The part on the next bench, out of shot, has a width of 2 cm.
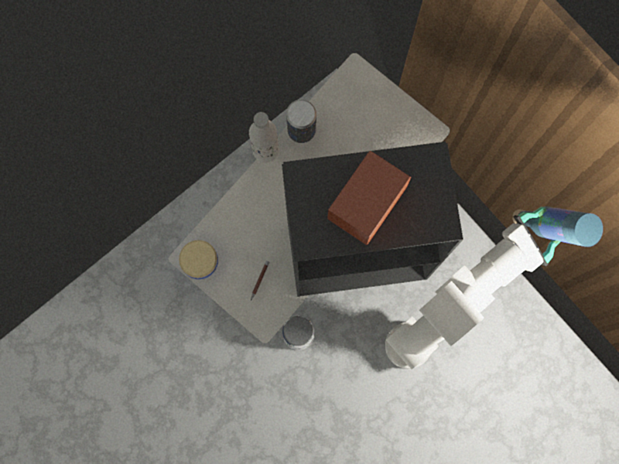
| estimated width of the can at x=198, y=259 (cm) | 9 |
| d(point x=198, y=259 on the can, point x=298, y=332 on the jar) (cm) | 29 |
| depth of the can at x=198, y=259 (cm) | 208 |
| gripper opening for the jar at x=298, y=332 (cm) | 7 |
